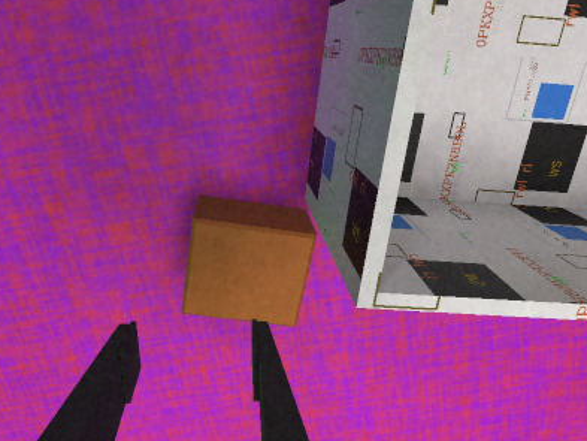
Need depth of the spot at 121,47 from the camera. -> 16.9 cm
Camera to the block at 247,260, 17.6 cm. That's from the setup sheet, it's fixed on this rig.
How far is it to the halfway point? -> 8.8 cm
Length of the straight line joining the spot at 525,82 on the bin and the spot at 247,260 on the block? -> 13.4 cm
